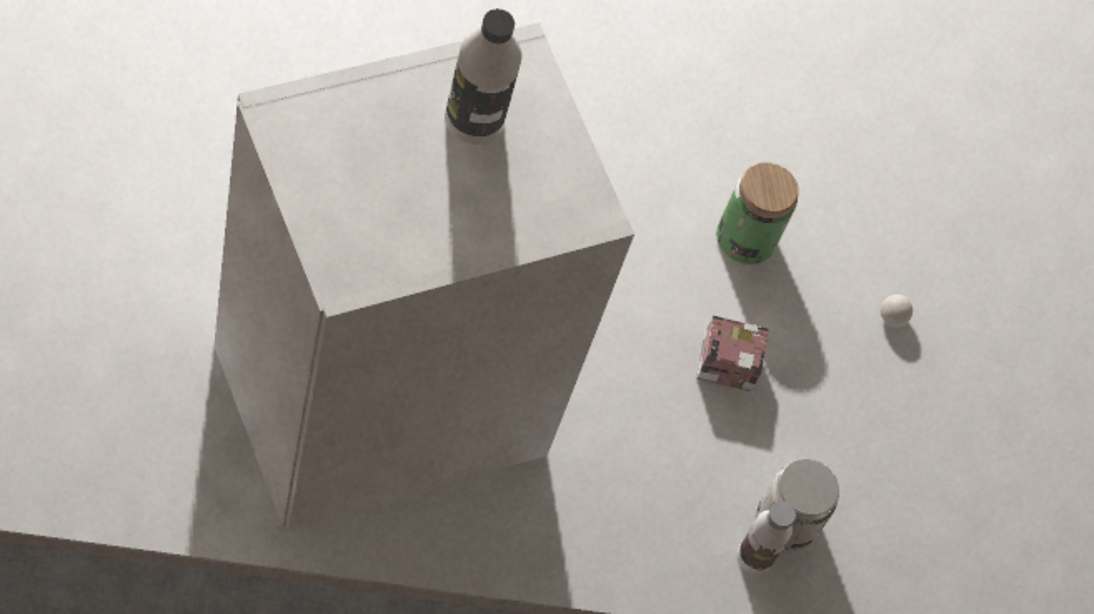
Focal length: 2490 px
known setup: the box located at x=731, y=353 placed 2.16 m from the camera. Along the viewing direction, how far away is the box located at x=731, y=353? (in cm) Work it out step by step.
Depth = 216.0 cm (as stated)
So the depth is 216.0 cm.
